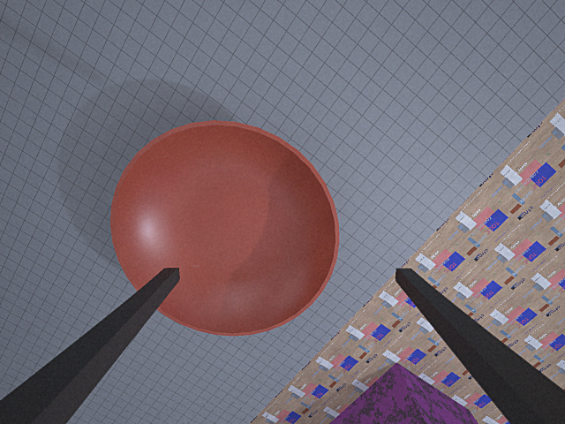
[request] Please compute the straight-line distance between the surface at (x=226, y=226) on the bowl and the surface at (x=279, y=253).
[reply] 2.1 inches
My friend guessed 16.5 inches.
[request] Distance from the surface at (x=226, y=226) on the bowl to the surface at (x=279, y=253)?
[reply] 2.1 inches
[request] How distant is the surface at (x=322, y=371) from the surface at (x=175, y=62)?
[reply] 47.3 inches
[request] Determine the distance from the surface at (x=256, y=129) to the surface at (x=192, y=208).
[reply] 3.9 inches
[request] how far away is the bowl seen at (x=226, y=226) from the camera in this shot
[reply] 9.3 inches
